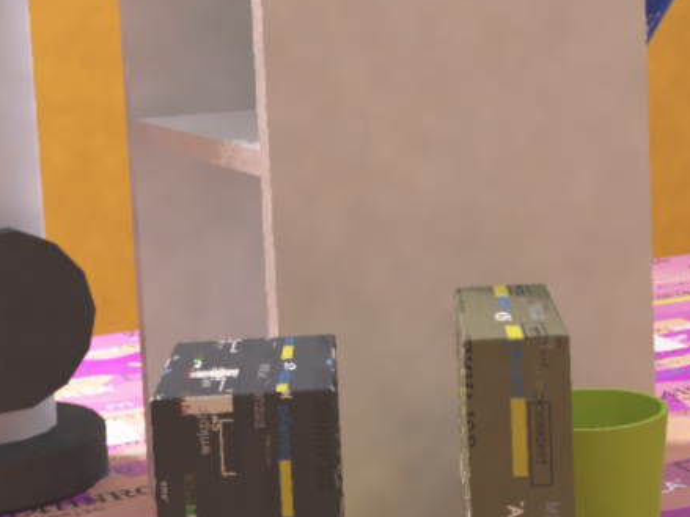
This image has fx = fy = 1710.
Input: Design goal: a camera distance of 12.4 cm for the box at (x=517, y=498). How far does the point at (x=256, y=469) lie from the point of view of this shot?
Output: The depth is 59.1 cm.
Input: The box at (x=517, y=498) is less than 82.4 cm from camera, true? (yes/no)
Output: yes
